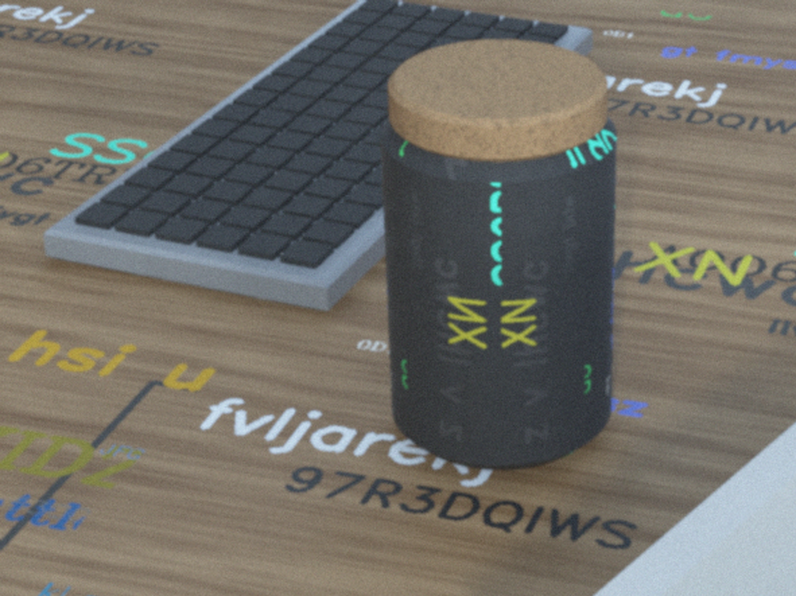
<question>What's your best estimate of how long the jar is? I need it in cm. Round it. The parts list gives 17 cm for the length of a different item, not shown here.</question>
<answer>The overall length of the jar works out to 15 cm.</answer>
